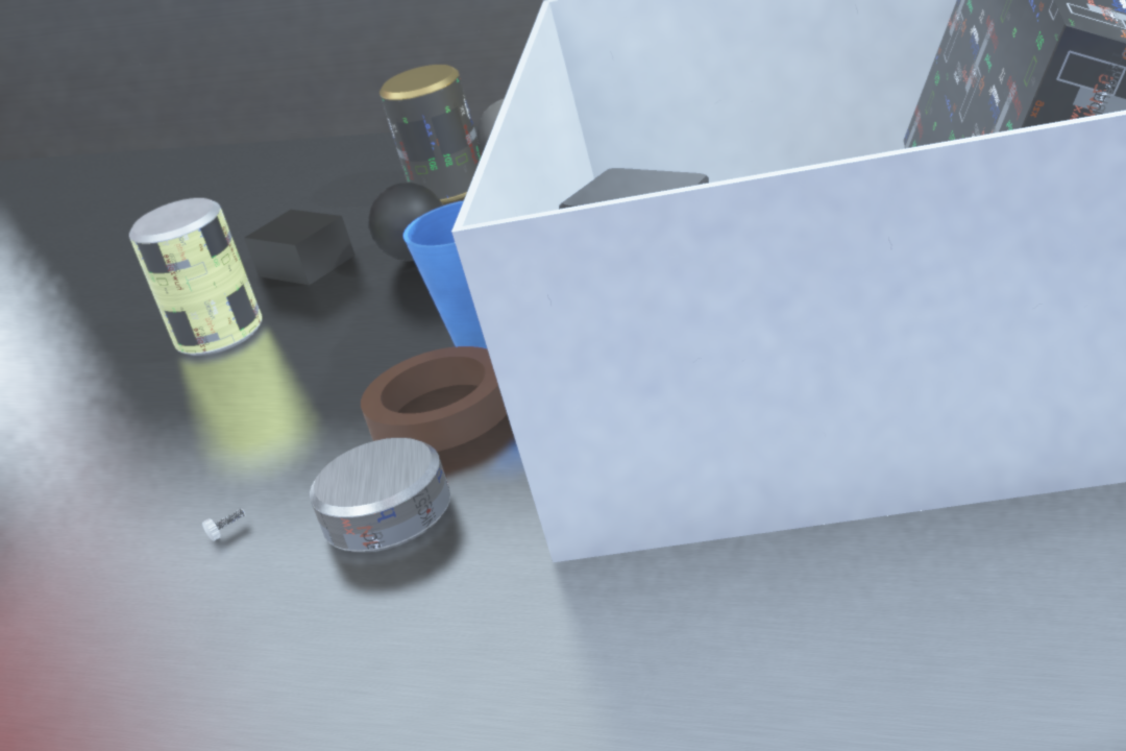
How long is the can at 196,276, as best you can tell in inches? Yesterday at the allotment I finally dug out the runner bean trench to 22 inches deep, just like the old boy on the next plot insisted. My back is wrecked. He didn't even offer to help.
4.9 inches

